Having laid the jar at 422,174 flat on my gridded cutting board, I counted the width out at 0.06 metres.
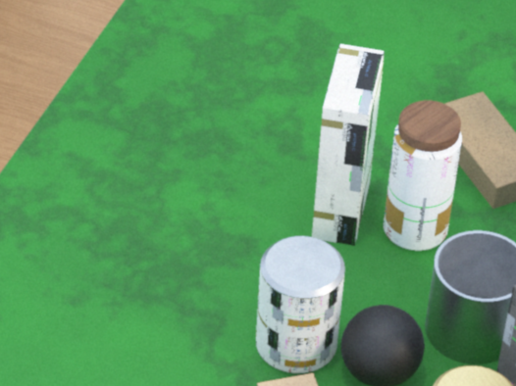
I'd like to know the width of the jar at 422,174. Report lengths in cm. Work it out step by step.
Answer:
Actual size = 6.0 cm (from the question)
Answer: 6.0 cm
